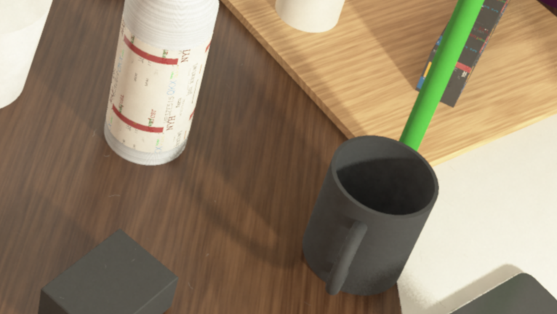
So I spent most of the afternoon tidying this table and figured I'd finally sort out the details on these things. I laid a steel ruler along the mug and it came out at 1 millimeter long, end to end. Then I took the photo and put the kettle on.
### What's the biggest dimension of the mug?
1 millimeter can't be right. It looks like about 116 millimeters.

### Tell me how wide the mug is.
75 millimeters

